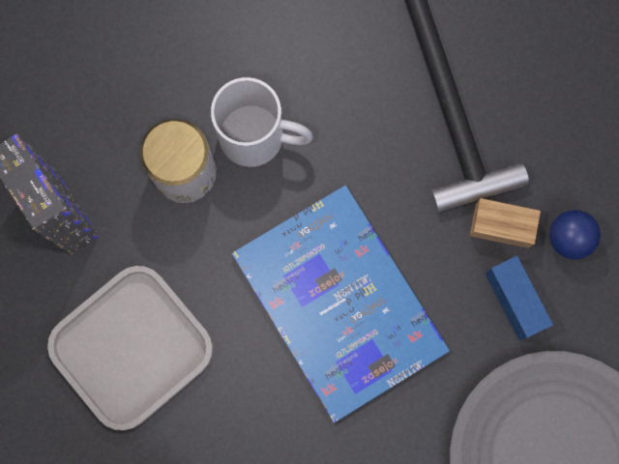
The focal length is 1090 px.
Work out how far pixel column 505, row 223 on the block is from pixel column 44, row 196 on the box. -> 51 cm
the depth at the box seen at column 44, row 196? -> 109.6 cm
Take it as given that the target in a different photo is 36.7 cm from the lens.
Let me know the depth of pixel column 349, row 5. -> 131.6 cm
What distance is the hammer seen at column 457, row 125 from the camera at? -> 126.7 cm
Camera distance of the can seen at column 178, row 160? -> 117.3 cm
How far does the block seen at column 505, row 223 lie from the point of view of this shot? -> 124 cm
